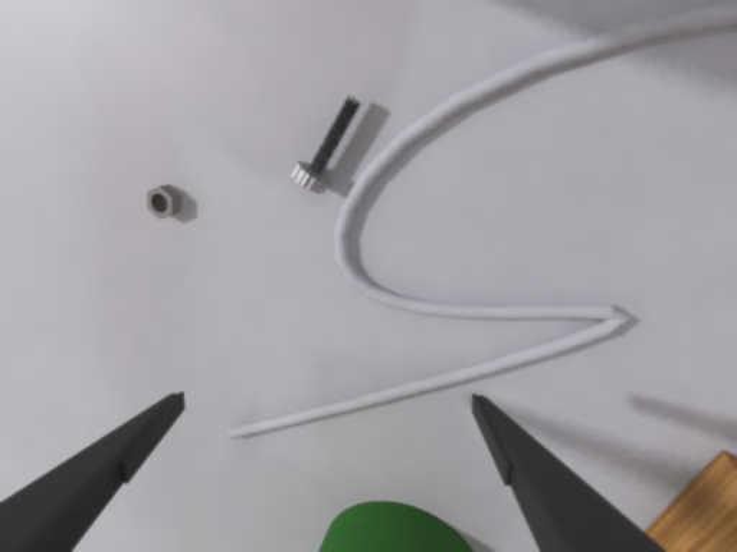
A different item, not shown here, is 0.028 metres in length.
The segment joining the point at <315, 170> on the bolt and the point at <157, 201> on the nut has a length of 0.08 metres.
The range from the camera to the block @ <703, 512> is 0.164 metres.
